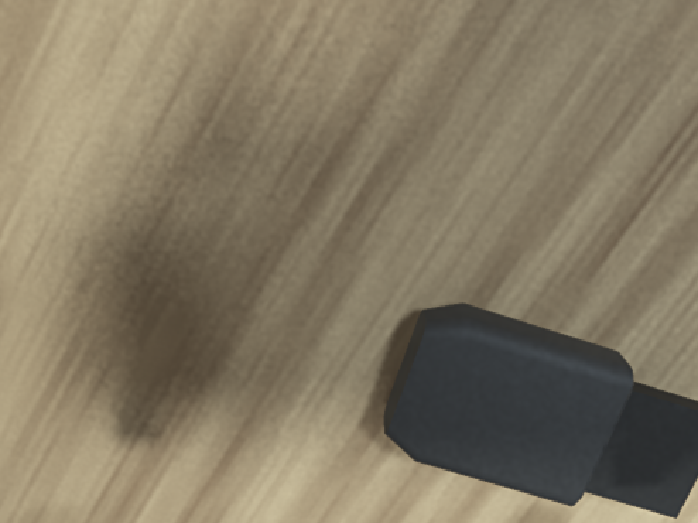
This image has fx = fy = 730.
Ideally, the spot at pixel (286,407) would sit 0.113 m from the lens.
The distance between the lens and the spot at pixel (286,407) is 0.127 m.
